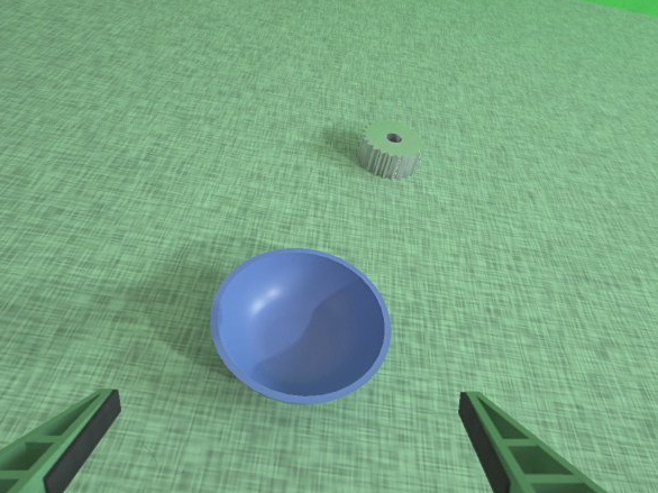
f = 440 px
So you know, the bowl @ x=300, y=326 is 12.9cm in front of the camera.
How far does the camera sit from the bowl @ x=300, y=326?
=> I'll go with the given 12.9cm.
